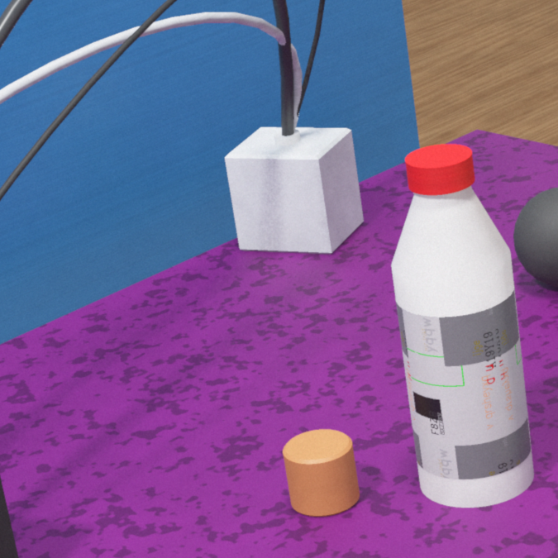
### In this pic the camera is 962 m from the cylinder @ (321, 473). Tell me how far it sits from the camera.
Roughly 962 mm. The 962 m figure must have the wrong number or unit.

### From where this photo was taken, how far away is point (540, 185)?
It's roughly 1331 mm from the lens.

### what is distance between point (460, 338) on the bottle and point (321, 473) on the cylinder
roughly 96 mm

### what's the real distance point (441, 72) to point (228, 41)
Just about 2284 mm.

